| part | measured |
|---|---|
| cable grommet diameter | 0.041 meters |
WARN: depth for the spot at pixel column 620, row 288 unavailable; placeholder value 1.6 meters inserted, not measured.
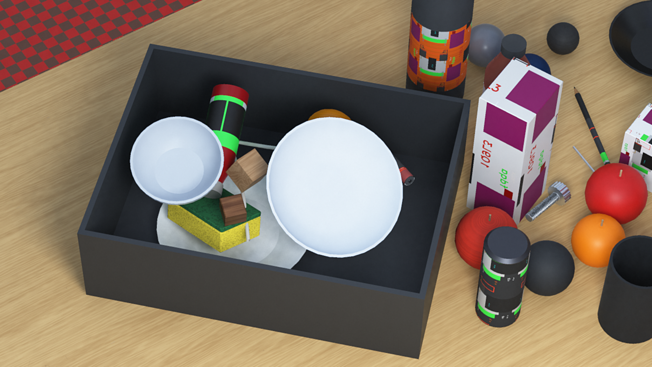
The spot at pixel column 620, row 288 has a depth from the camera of 2.1 meters.
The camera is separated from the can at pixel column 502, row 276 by 2.1 meters.
